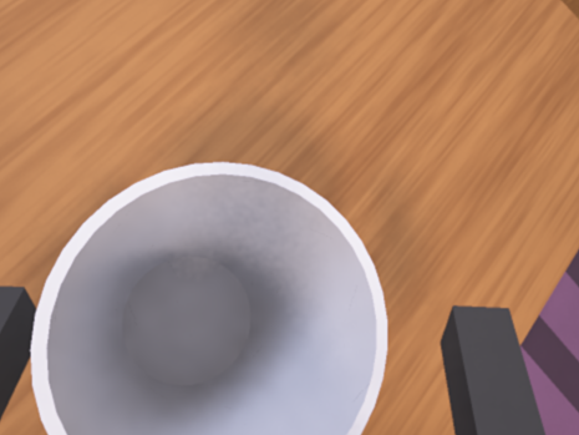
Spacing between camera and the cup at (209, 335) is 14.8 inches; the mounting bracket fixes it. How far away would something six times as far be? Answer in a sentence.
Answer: That would be 88.8 inches.
